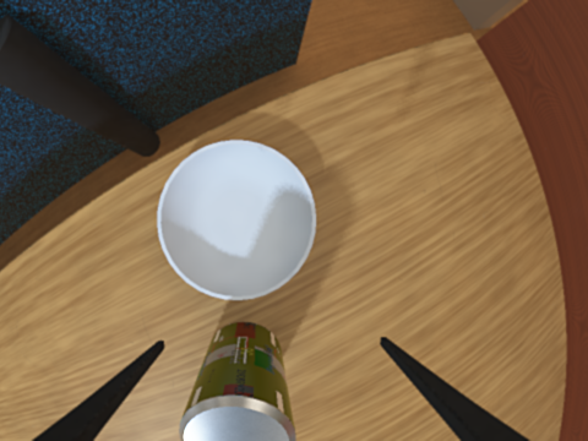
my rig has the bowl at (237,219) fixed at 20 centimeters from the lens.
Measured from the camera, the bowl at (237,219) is 20 centimeters away.
